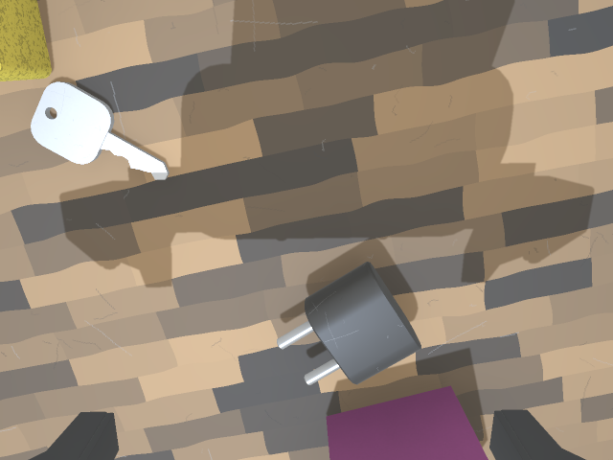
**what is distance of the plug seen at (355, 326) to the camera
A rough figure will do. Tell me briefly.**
The camera is separated from the plug seen at (355, 326) by 6 inches.

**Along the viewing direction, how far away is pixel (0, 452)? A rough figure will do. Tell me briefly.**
The depth of pixel (0, 452) is 8 inches.

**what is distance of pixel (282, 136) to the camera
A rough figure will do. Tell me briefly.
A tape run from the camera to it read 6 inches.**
The distance between the lens and pixel (282, 136) is 6 inches.

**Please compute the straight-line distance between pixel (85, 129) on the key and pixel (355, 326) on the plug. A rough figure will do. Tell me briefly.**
The distance from pixel (85, 129) on the key to pixel (355, 326) on the plug is 4 inches.

